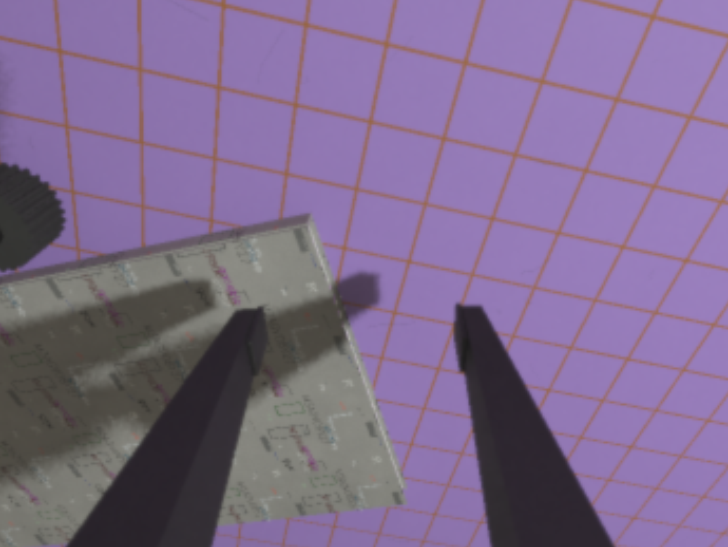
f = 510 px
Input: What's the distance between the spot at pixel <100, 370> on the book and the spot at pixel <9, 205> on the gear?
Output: 86 mm
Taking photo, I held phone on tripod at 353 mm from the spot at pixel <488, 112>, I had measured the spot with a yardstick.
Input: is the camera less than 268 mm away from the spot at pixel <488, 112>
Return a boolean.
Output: False
